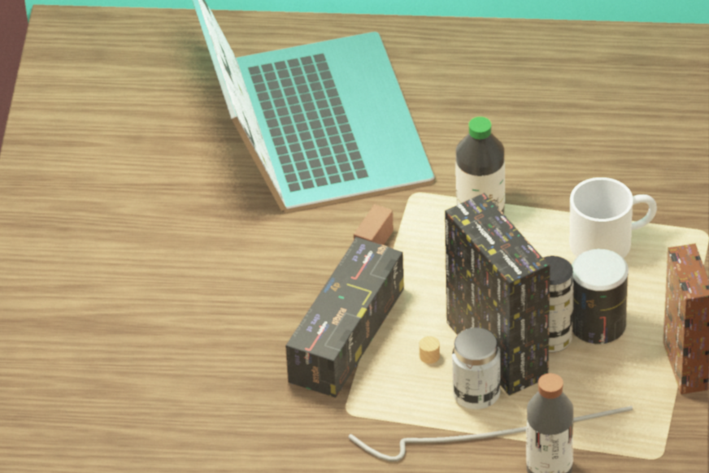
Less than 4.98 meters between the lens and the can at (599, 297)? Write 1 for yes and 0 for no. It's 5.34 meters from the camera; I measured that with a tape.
0

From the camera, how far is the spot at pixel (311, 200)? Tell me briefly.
That's 5.66 meters.

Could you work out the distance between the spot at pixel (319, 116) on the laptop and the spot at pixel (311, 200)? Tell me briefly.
Straight line: 0.21 meters.

